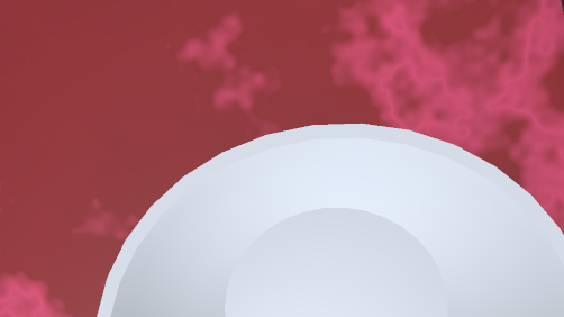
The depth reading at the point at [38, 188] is 17 centimeters.
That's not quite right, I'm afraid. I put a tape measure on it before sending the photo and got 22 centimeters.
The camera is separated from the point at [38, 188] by 22 centimeters.
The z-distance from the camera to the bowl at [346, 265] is 22 centimeters.
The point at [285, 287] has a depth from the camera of 22 centimeters.
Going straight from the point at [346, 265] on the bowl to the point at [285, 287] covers 2 centimeters.
